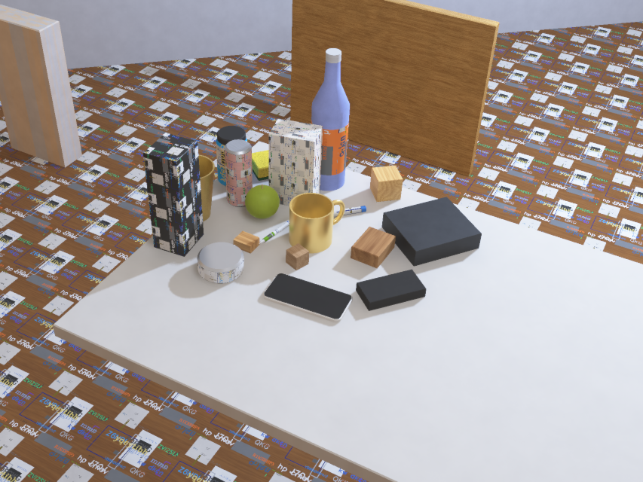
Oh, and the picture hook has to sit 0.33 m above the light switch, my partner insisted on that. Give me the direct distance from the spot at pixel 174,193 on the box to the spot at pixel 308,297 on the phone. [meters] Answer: 0.3 m.
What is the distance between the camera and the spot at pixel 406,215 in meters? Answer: 1.63 m.
